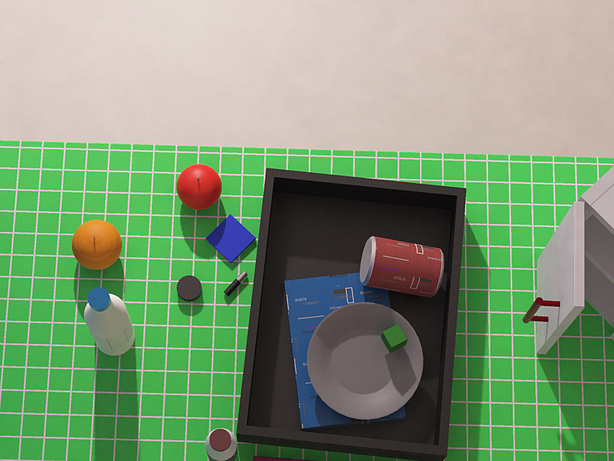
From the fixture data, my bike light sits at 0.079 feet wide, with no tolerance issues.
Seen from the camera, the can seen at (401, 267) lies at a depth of 7.3 feet.
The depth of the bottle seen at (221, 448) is 6.9 feet.
